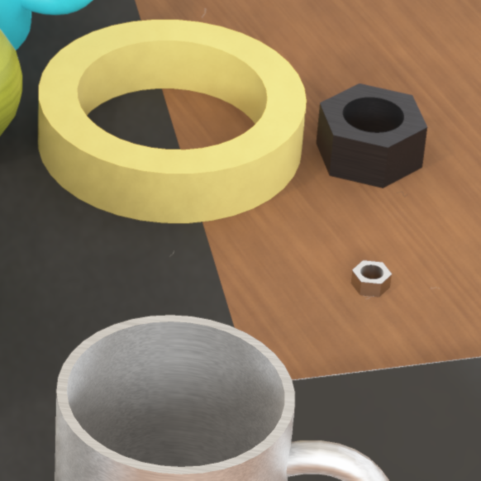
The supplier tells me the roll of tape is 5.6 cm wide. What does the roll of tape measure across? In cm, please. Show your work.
Actual size ≈ 5.6 cm (given)
So the width is 5.6 cm.
